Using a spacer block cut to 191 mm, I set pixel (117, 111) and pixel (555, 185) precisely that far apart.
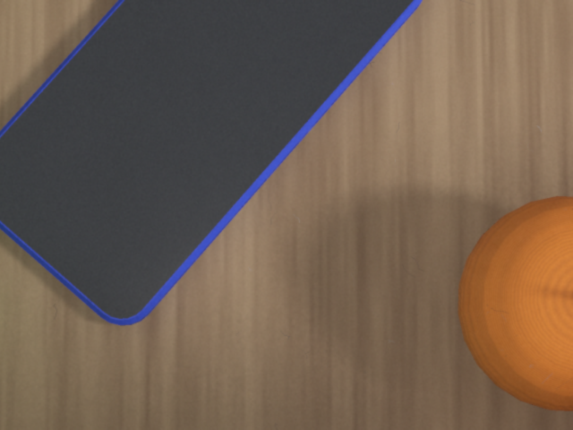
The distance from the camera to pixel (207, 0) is 565 mm.
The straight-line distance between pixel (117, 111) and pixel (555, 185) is 191 mm.
